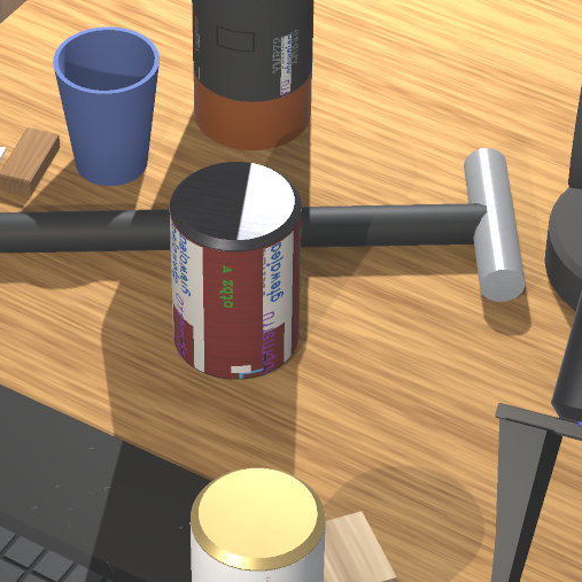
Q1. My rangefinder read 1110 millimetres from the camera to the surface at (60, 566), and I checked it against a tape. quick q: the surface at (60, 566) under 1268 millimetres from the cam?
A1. Yes

